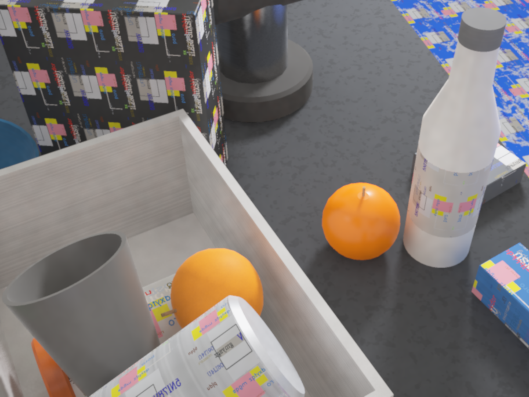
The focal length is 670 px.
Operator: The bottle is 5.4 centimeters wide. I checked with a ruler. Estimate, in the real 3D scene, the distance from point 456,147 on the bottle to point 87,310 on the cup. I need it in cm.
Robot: 26.5
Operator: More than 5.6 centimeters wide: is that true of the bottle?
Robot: no
